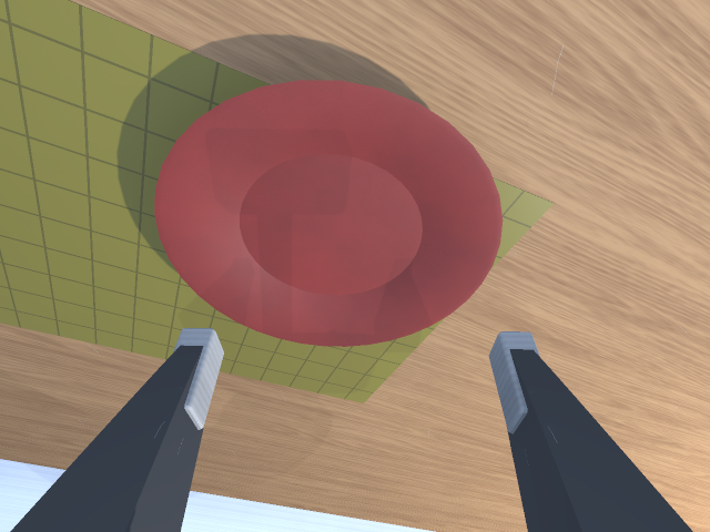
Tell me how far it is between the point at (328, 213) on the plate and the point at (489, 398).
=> 24 centimetres
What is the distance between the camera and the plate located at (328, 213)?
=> 21 centimetres
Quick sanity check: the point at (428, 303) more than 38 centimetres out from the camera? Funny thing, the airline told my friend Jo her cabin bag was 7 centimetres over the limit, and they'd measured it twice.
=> nope
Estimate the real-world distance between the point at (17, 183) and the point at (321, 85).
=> 17 centimetres
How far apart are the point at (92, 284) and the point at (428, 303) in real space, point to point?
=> 21 centimetres
